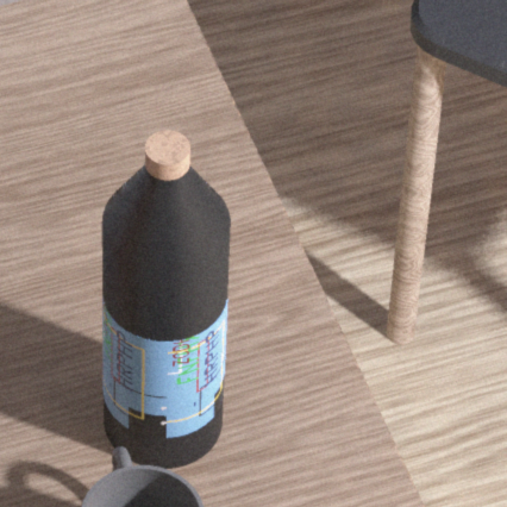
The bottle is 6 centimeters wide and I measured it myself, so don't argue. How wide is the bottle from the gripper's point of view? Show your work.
Physical size = 6.0 cm, as given
So the width is 6.0 cm.
